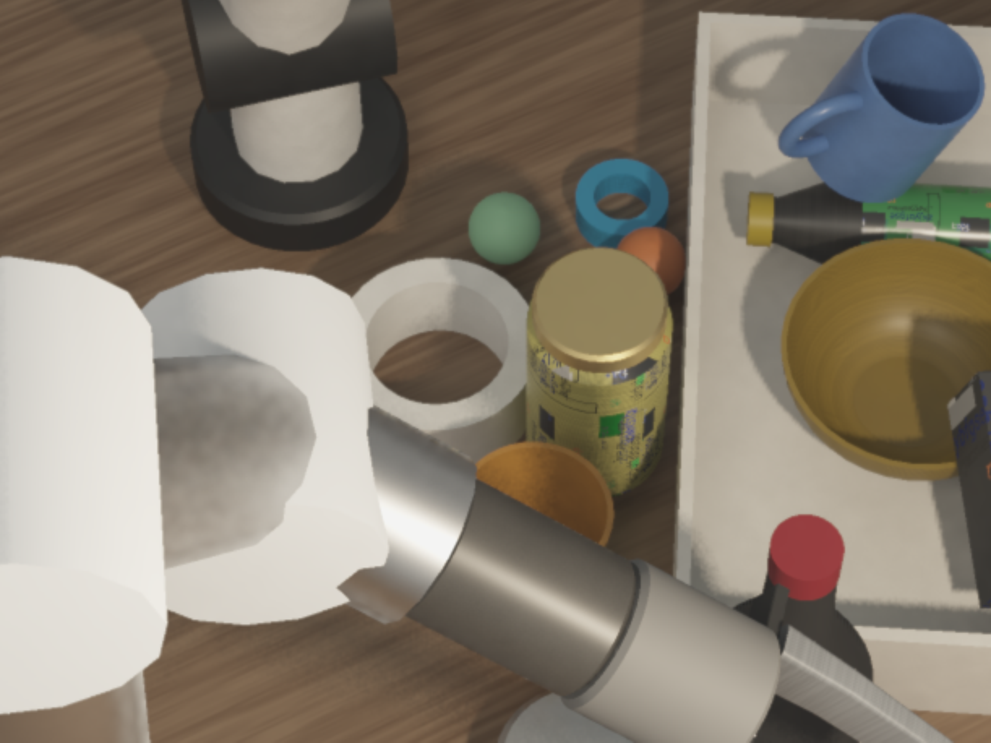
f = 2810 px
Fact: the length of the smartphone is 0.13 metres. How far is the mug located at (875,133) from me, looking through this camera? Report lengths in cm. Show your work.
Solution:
True span ≈ 10.5 cm
Opposite edges: (825, 181), (957, 33)
Span in the image = sqrt((957 - 825)^2 + (181 - 33)^2) = 198 px
Distance from the camera = focal length * true span / span in the image = 2810 * 10.5 / 198 = 149.0 cm
